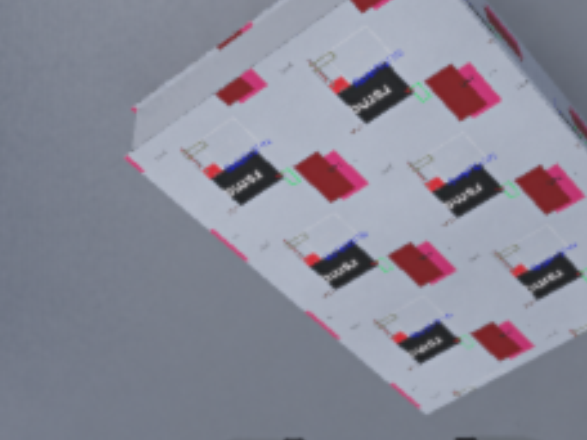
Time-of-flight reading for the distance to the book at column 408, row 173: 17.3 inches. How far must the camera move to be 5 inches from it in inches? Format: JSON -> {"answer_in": 12.3}
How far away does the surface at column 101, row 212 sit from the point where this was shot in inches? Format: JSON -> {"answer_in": 19.3}
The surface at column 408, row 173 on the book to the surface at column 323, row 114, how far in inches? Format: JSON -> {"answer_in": 1.8}
